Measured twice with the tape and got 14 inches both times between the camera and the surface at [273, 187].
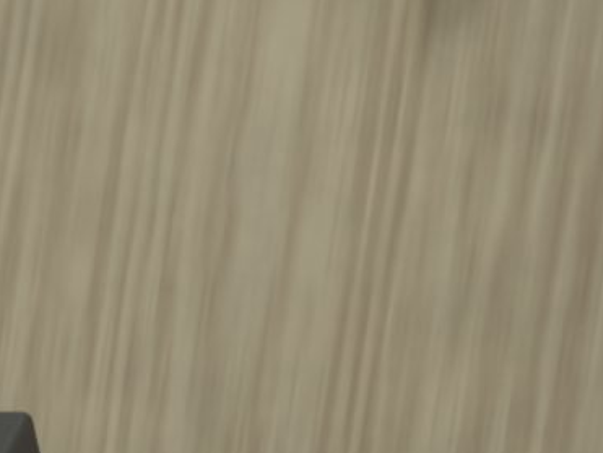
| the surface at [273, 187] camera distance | 14 inches |
